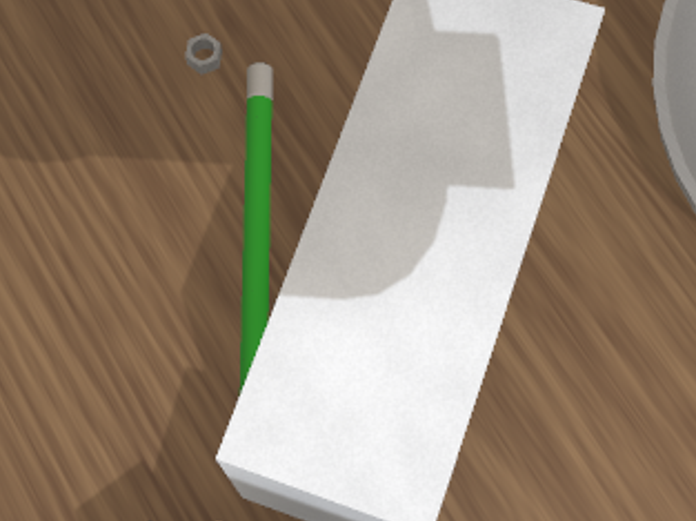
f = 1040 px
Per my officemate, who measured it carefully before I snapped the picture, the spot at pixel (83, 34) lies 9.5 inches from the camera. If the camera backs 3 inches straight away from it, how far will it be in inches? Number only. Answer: 12.5
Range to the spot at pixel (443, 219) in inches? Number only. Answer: 6.9
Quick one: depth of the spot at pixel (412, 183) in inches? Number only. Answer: 6.9
